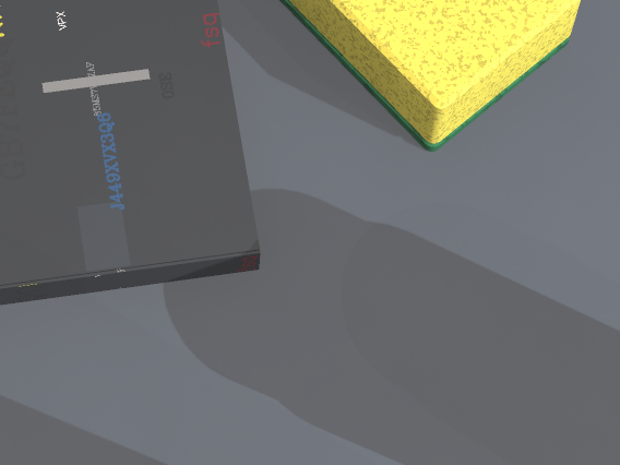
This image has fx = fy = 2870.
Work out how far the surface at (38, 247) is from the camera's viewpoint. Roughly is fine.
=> Close to 95 centimeters.
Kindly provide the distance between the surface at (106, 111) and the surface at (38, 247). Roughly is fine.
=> Straight line: 5 centimeters.
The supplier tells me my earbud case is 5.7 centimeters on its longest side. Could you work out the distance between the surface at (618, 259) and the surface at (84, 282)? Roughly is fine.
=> Somewhere around 18 centimeters.
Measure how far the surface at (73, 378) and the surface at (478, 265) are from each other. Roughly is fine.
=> The distance is about 14 centimeters.
